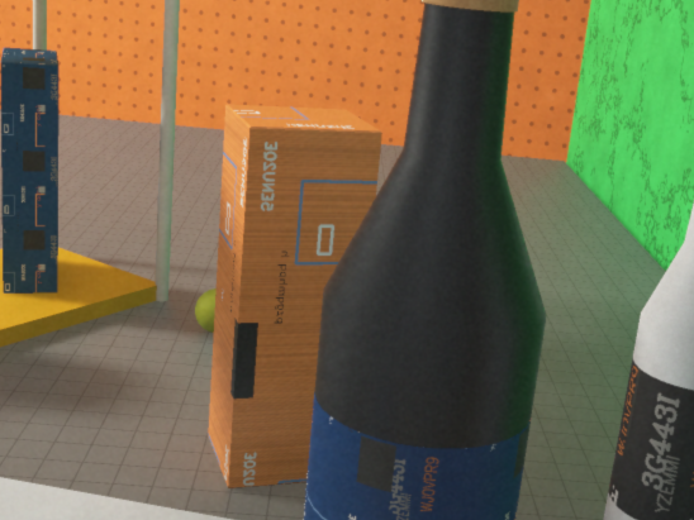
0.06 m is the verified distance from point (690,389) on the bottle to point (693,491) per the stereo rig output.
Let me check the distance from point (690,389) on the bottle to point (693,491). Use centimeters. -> 6 cm.
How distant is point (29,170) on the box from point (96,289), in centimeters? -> 12.4 cm.
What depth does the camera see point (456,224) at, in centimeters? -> 36.8 cm.
